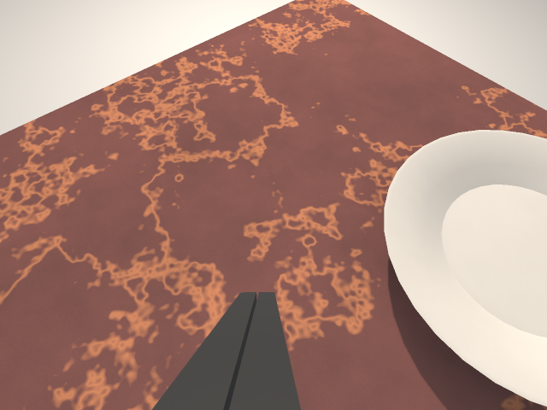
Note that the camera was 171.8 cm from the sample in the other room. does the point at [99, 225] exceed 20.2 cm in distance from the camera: Yes.
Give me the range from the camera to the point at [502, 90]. Looks like 35.9 cm.
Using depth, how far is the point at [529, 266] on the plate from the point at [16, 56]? Just about 189.6 cm.
